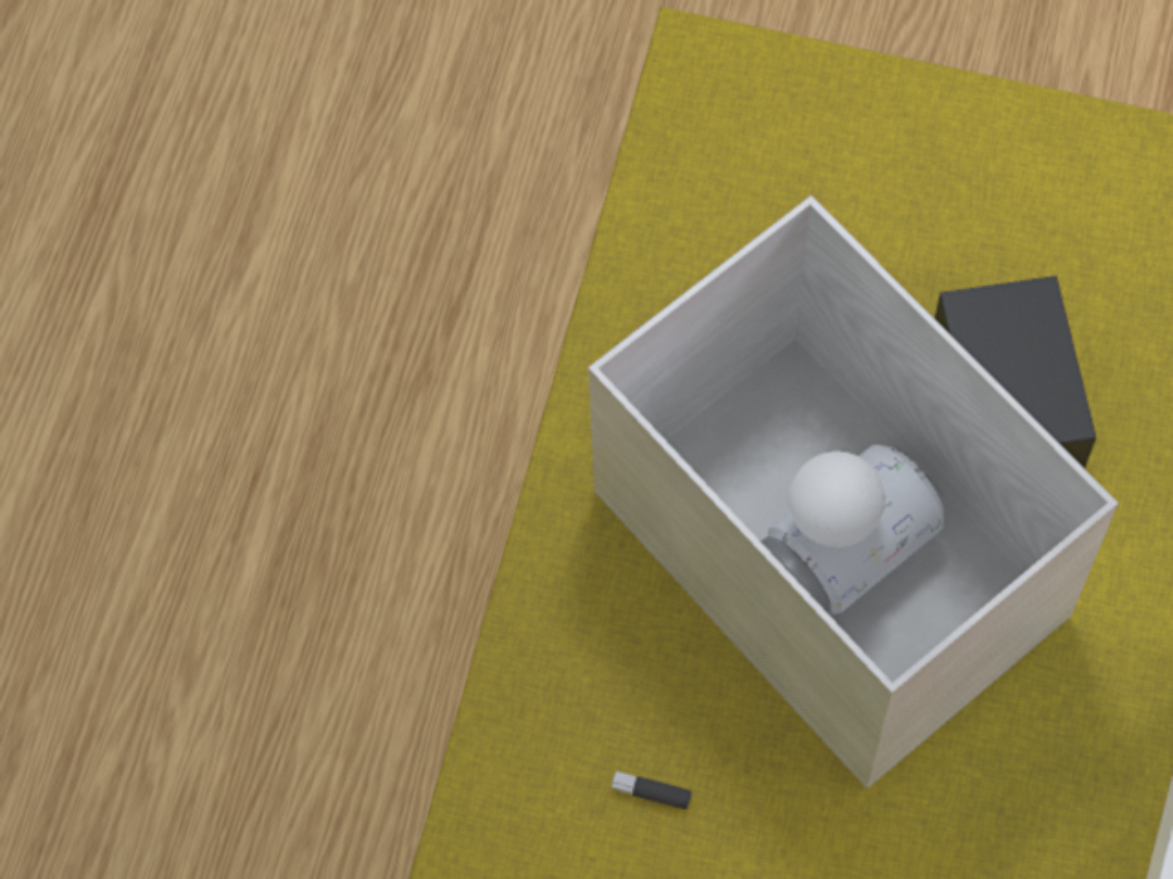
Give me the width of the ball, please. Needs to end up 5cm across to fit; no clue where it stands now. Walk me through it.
Depth ~ 191.0 cm
Edge pixels: (789, 499), (884, 499)
Apparent size = 884 - 789 = 95 px
Focal length ~ 2770 px
True size = depth * apparent size / focal length = 191.0 * 95 / 2770 = 6.6 cm
